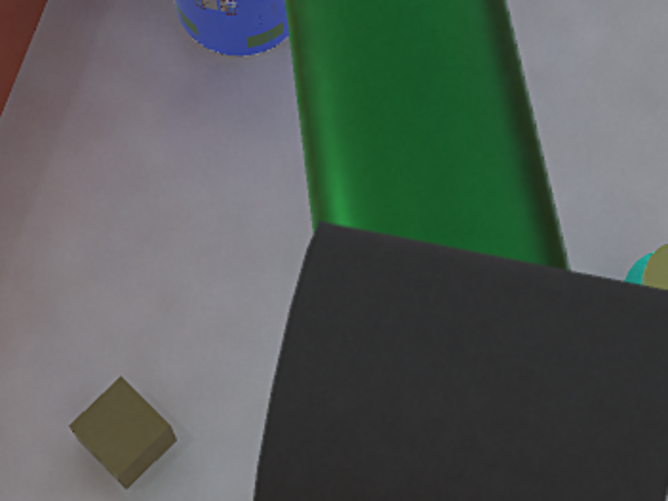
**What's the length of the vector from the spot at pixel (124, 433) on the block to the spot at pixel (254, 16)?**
20.6 centimeters.

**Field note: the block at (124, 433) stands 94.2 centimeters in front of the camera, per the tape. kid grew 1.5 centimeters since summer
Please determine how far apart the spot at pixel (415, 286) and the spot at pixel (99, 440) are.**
62.3 centimeters.

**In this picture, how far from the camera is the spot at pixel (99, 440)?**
94.1 centimeters.

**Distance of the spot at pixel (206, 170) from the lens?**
101.4 centimeters.

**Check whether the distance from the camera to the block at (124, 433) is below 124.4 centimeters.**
Yes.

